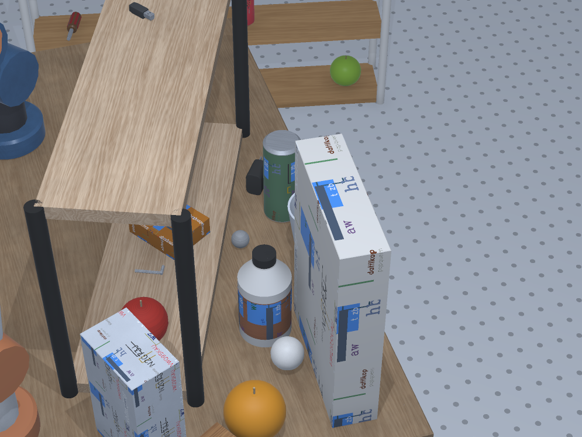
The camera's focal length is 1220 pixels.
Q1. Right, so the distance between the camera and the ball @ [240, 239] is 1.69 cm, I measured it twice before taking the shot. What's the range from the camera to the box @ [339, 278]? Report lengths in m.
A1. About 1.3 m.

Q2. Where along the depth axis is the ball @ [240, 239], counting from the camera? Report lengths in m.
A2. That 1.69 cm doesn't fit this picture. I'd estimate 1.69 m.

